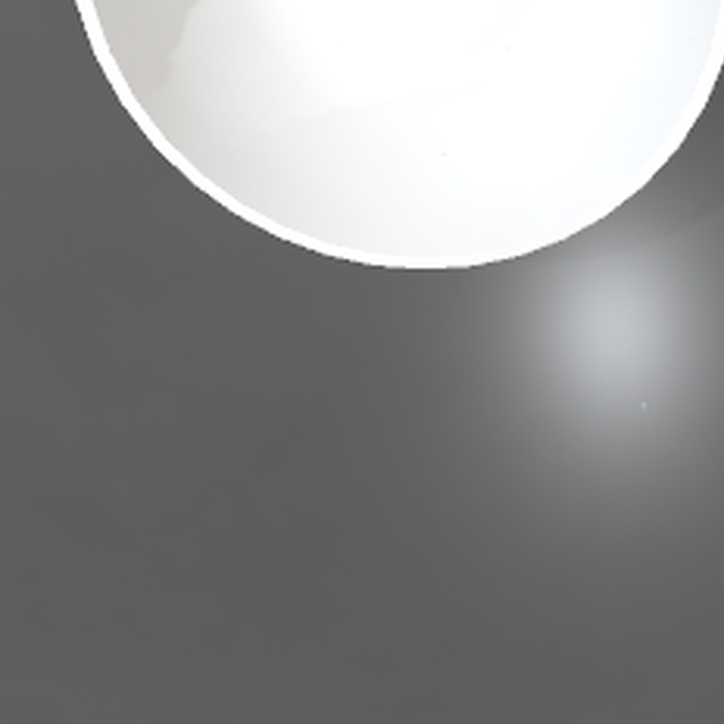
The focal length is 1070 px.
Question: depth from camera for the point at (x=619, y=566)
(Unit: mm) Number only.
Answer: 345

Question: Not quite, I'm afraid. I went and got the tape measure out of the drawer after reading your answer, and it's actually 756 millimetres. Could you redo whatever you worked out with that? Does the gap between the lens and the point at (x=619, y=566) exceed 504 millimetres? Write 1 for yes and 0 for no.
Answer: 1

